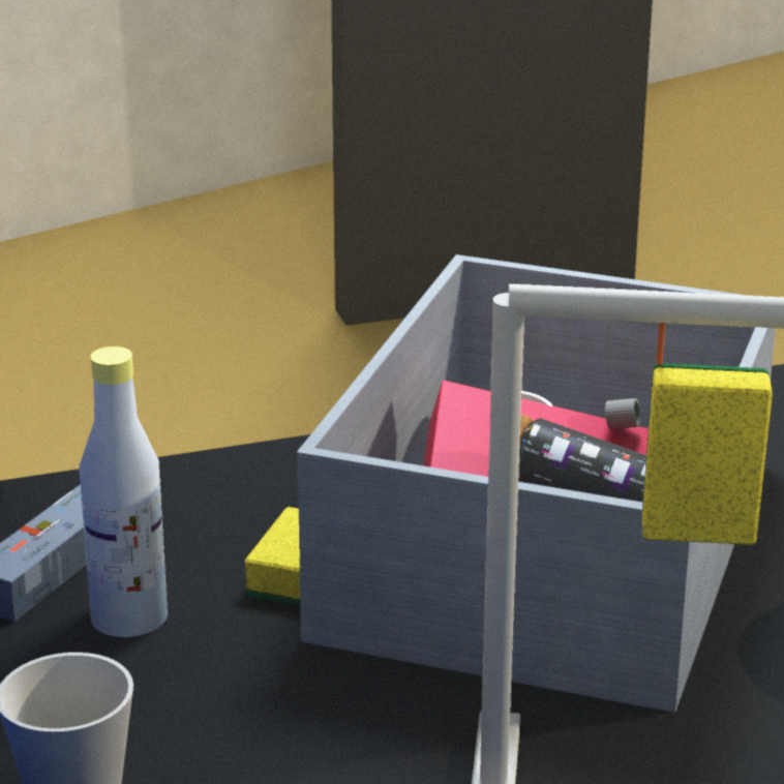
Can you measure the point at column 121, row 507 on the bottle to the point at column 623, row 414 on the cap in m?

0.42m

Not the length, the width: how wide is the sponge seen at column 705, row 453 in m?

0.07m

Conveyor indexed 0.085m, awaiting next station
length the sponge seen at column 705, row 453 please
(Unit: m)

0.11m

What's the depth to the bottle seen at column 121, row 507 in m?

1.48m

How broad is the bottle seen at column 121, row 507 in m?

0.06m

